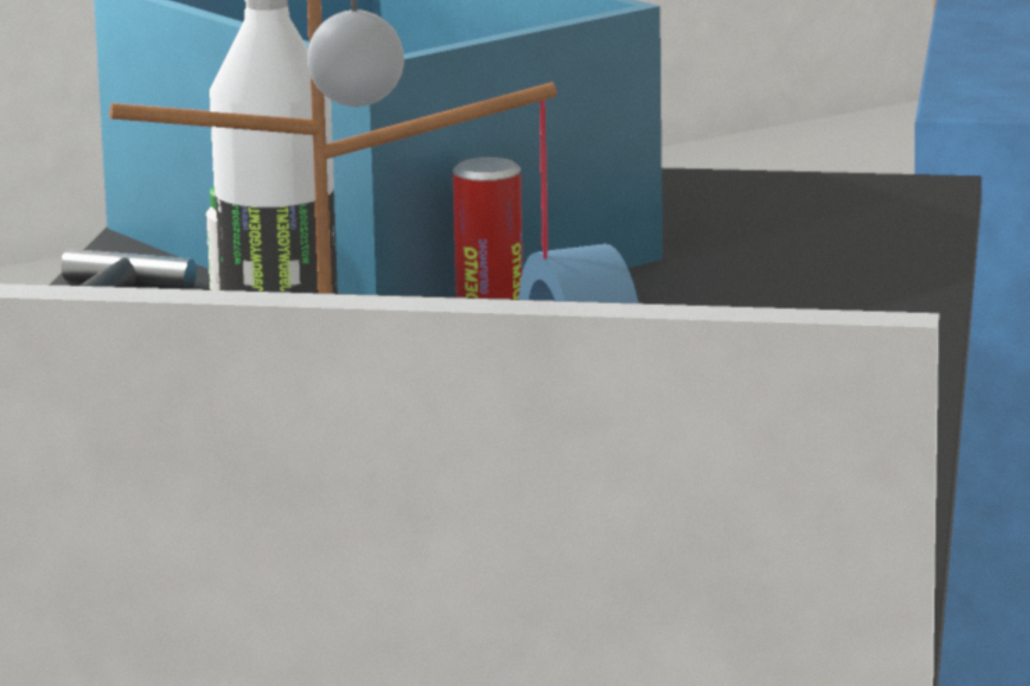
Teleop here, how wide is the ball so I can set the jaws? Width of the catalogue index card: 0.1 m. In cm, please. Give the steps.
Depth ≈ 187.2 cm
Endpoints: (308, 59), (402, 59)
Apparent span = 402 - 308 = 94 px
Focal length ≈ 3210 px
Physical span = depth · apparent span / focal length = 187.2 · 94 / 3210 = 5.5 cm
